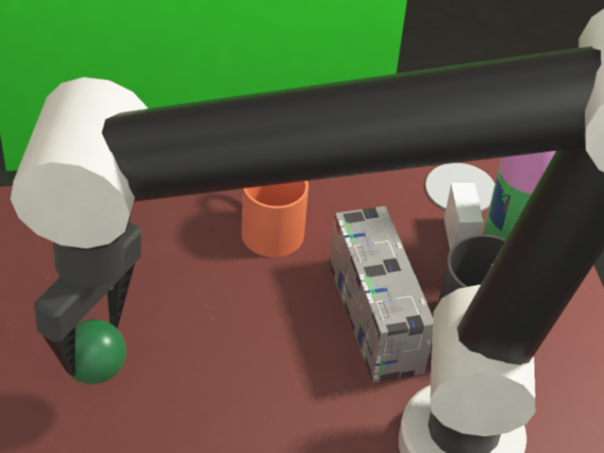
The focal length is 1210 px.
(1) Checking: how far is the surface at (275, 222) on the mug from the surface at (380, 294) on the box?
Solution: 17.6 centimetres or so.
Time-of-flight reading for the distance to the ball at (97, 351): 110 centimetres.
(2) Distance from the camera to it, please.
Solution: Based on your figure, 110 centimetres.
